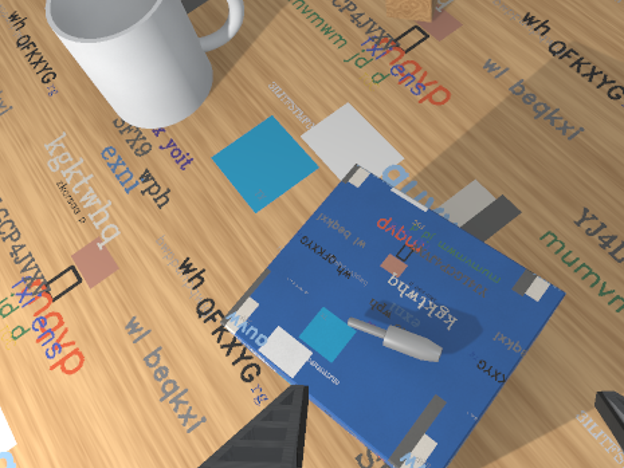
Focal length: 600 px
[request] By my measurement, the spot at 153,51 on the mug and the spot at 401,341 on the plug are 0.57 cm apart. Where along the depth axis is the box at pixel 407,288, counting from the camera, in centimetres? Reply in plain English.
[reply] Around 27.2 cm.
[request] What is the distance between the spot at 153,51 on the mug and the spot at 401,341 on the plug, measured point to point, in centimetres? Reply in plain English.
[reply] I think there's been a mix-up: it looks like 22.7 cm, not 0.57 cm.
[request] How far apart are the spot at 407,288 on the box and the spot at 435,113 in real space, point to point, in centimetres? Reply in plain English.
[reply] It's about 15.5 cm.
